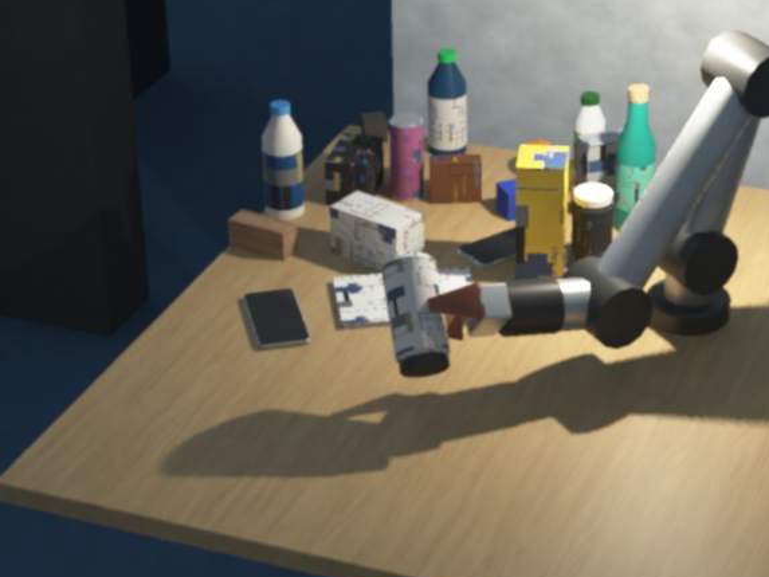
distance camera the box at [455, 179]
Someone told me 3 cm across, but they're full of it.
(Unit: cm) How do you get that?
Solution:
Actual size ≈ 8.0 cm
Opposite edges: (430, 179), (481, 179)
Apparent size = 481 - 430 = 51 px
Focal length ≈ 2070 px
Depth = focal length * actual size / apparent size = 2070 * 8.0 / 51 = 324.7 cm
